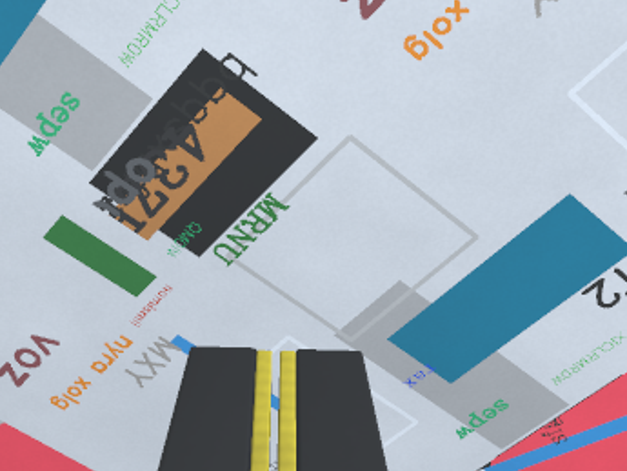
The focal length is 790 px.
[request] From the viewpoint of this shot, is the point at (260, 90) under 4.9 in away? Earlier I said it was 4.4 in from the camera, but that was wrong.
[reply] nope
